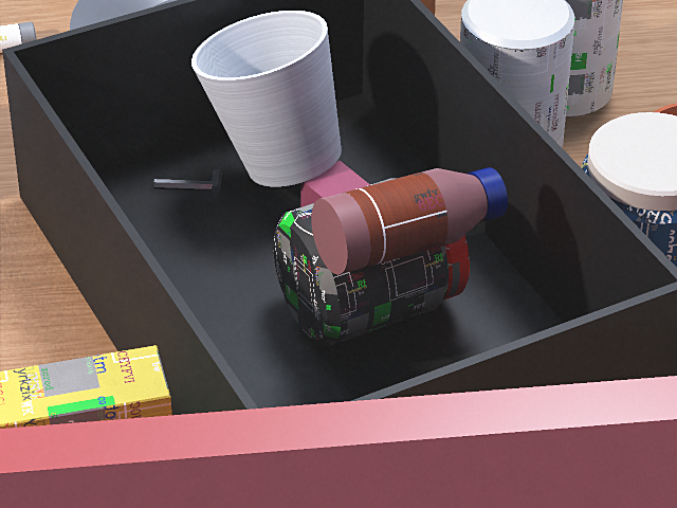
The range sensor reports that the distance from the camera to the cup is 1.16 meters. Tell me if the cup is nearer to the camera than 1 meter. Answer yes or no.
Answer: no
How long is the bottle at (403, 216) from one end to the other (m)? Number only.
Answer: 0.1
